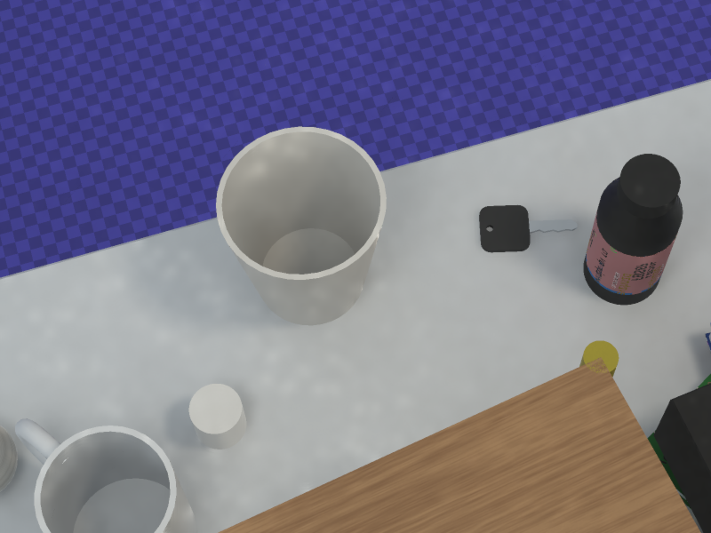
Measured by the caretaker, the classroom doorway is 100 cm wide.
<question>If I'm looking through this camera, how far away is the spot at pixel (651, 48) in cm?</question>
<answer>167.1 cm</answer>
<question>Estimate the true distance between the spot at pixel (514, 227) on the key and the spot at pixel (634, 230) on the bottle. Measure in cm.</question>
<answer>10.8 cm</answer>
